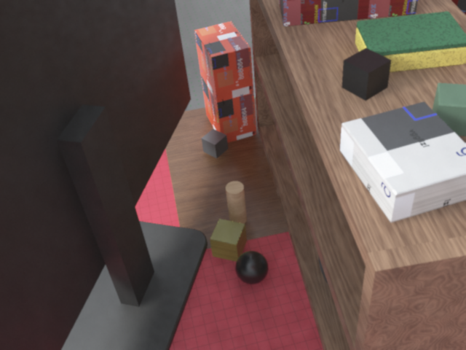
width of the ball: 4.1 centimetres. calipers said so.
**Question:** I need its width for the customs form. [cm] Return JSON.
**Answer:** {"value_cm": 4.1}

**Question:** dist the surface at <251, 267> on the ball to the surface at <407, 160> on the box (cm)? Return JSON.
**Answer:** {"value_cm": 32.4}

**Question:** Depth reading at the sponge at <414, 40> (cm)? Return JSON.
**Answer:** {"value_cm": 52.7}

